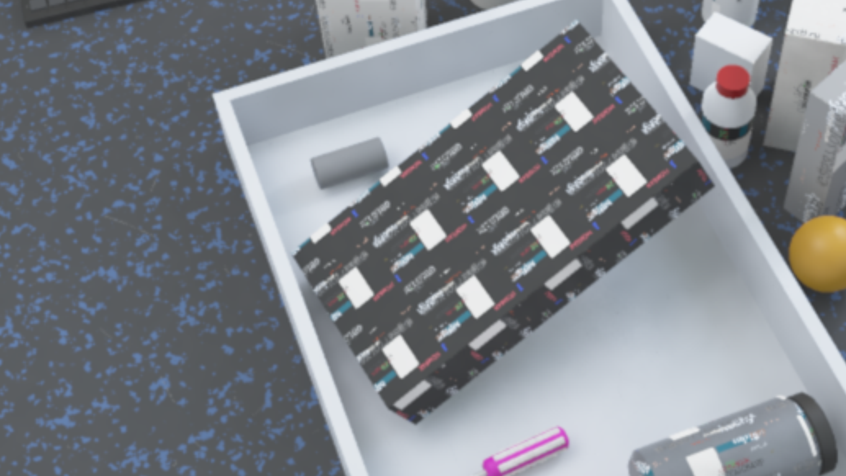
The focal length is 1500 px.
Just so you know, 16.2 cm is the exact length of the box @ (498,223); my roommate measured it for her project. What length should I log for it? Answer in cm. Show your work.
Actual size ≈ 16.2 cm (as stated)
No estimate is needed, so the answer is 16.2 cm.
